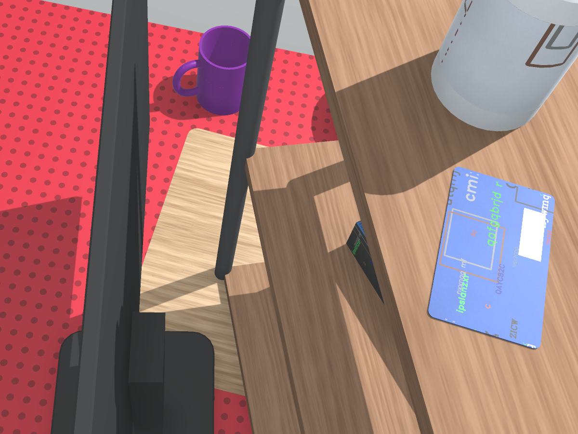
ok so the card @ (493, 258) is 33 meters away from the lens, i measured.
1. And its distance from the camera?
That 33 meters doesn't fit this picture. I'd estimate 0.368 meters.
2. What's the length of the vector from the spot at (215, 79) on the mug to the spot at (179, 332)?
approximately 0.322 meters
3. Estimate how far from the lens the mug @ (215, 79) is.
approximately 0.964 meters
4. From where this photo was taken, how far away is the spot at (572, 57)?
approximately 0.363 meters
